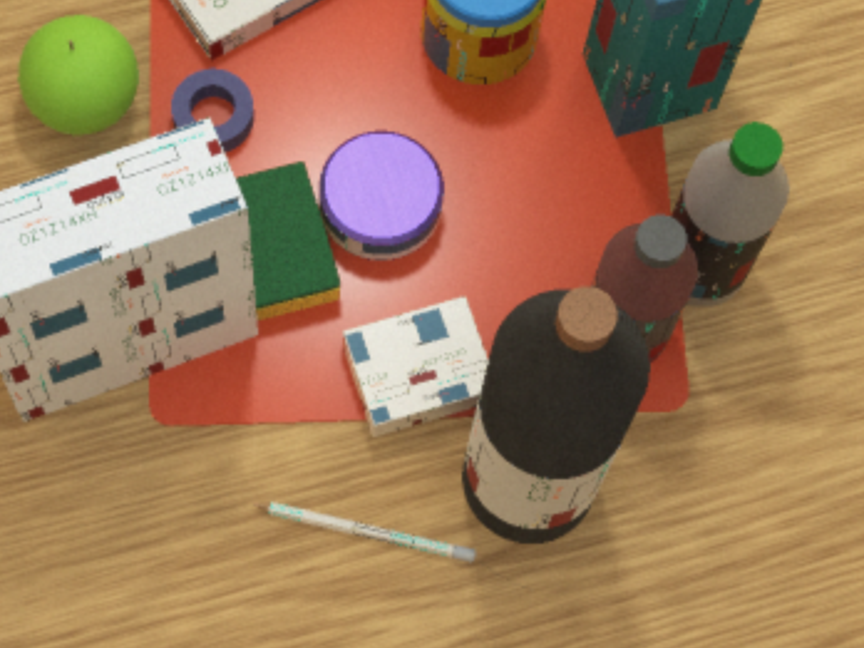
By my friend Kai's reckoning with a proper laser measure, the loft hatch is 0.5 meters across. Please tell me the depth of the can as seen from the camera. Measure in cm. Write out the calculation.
True size: about 8.4 cm
Opposite edges: (319, 196), (443, 196)
Apparent size = 443 - 319 = 124 px
Focal length: about 2000 px
Distance from the camera = focal length * true size / apparent size = 2000 * 8.4 / 124 = 135.5 cm
